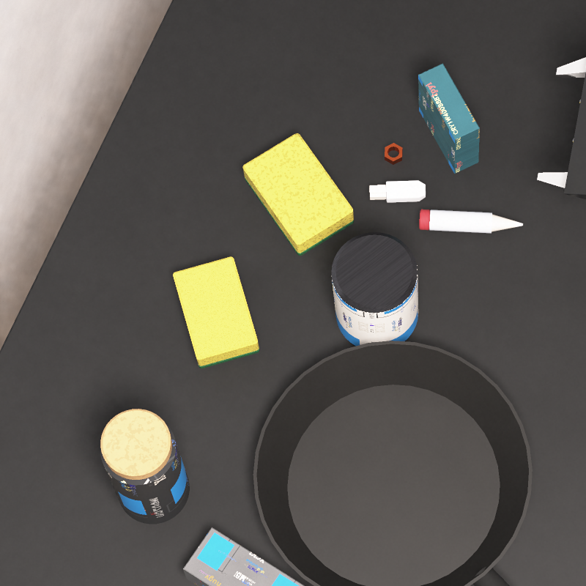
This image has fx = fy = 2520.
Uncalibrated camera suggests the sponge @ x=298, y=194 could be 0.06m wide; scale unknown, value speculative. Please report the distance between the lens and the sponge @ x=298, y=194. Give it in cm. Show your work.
Real size ≈ 6.4 cm
Opposite edges: (270, 214), (327, 173)
Size in pixels = √((327 − 270)² + (214 − 173)²) = 70 px
Distance from the camera = focal length × real size ÷ size in pixels = 2520 × 6.4 ÷ 70 = 230.4 cm
